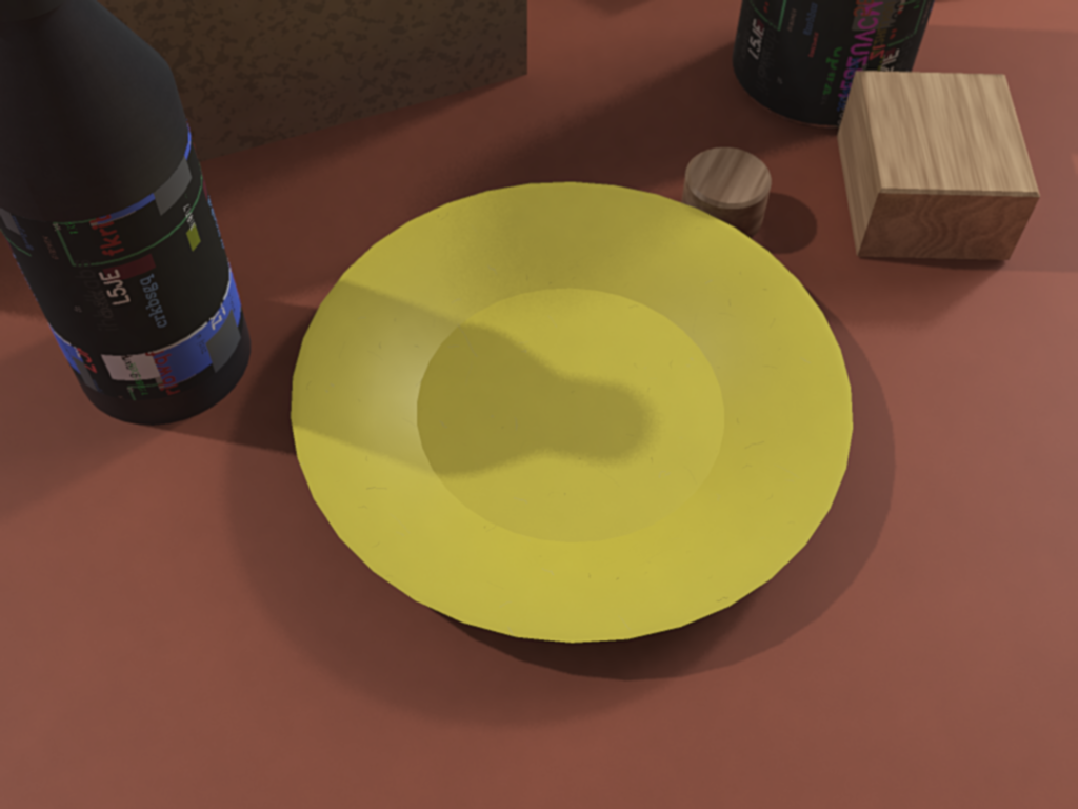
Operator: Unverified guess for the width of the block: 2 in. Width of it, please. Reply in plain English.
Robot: Somewhere near 2.8 in.
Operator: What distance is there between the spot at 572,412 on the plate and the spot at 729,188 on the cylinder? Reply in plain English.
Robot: They're about 4.2 in apart.
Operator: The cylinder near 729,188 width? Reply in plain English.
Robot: I'd put it at 1.3 in.
